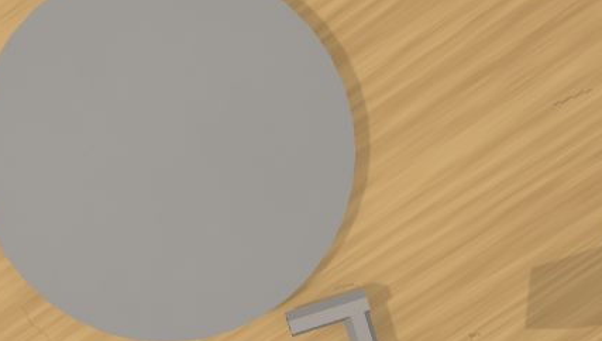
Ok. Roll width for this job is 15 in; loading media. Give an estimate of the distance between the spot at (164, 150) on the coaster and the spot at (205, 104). roughly 0.6 in
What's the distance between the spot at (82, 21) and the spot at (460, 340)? About 5.1 in, straight-line.
